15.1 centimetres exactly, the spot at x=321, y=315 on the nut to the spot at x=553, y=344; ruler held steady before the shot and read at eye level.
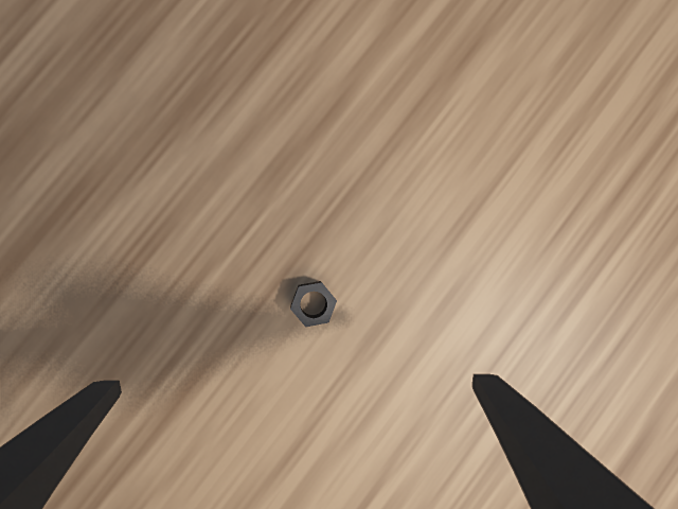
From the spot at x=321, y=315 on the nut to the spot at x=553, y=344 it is 15.1 centimetres.
